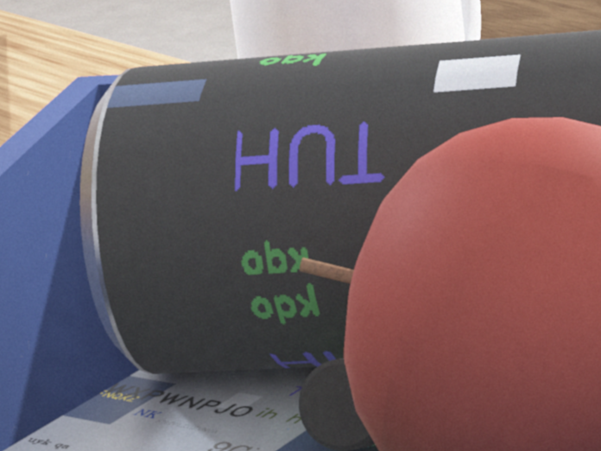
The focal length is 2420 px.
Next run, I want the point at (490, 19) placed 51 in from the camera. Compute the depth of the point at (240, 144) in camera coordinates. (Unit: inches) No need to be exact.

19 in.

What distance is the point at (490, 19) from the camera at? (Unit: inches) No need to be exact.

57 in.

